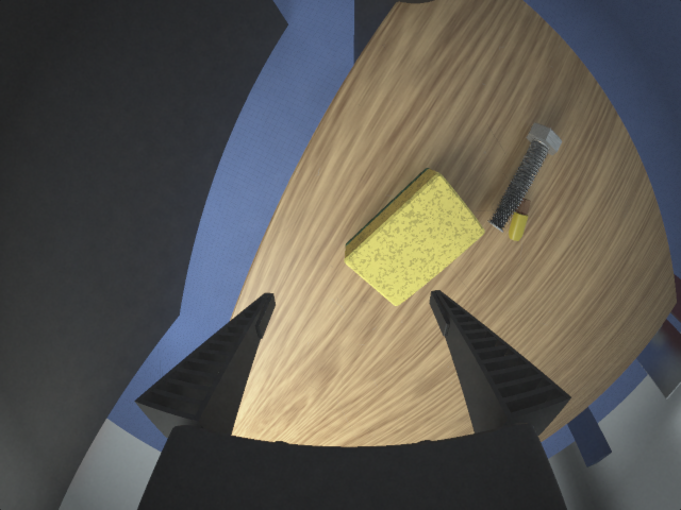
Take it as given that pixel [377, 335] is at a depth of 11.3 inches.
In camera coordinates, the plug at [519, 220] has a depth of 8.2 inches.
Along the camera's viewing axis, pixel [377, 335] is 11.3 inches out.
